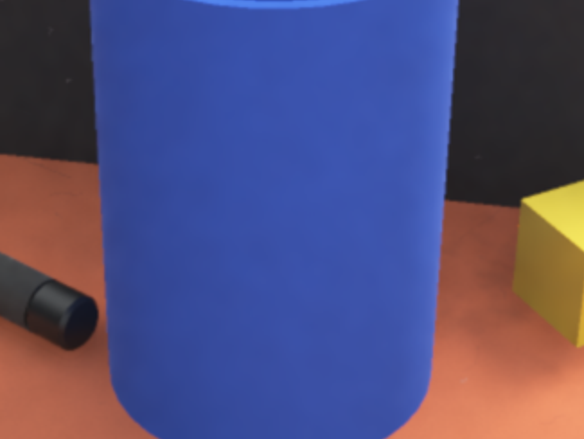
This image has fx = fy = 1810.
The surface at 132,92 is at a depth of 34.2 cm.
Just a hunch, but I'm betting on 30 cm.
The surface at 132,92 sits 34.2 cm from the camera.
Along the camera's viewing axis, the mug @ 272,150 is 33.5 cm out.
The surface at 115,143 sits 35.4 cm from the camera.
